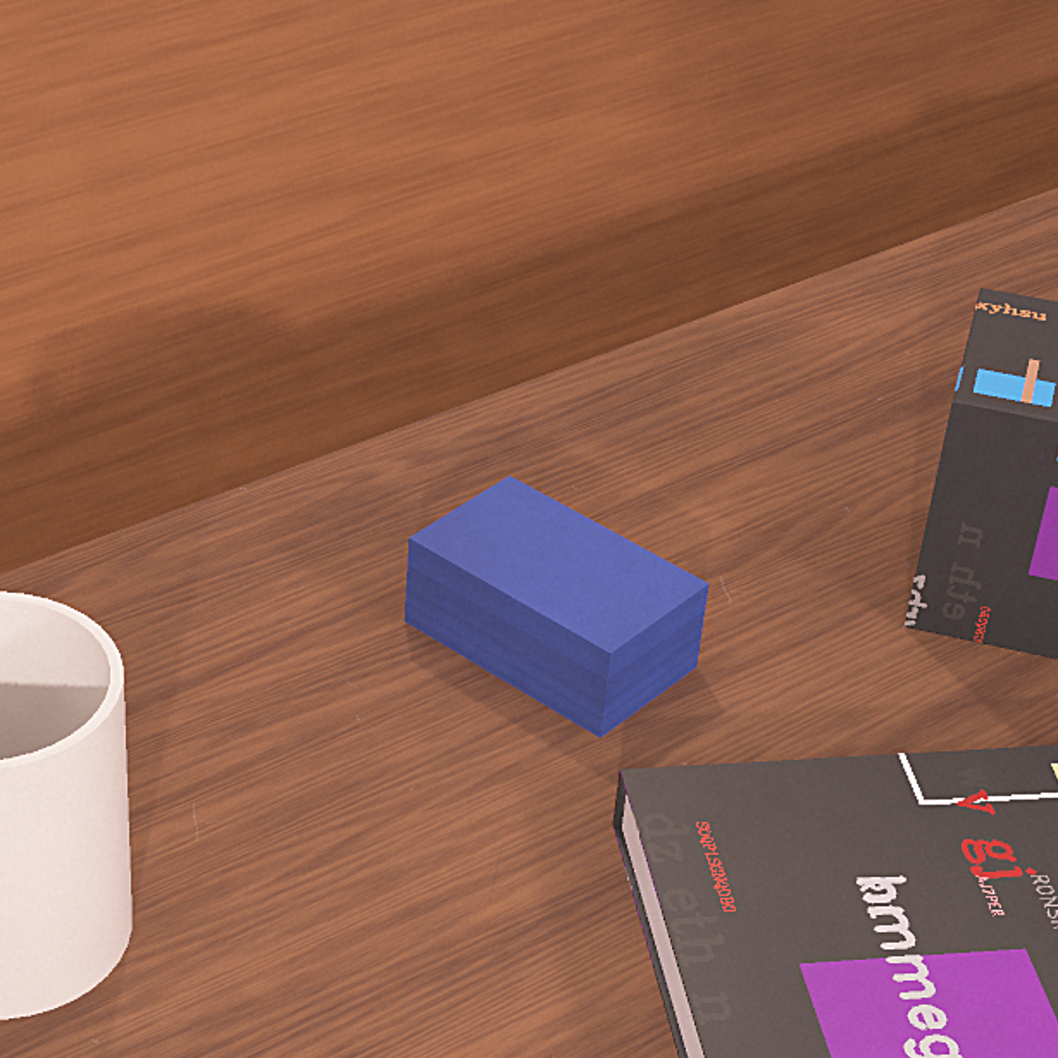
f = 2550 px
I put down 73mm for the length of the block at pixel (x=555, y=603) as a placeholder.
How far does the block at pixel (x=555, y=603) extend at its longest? approx. 85mm
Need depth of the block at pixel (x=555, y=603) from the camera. approx. 714mm
